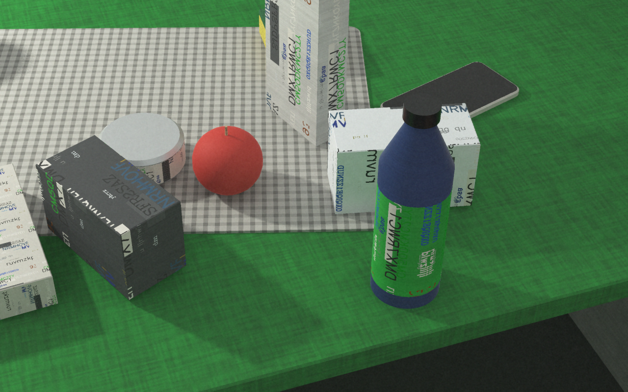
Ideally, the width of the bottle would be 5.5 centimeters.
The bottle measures 6.1 centimeters across.
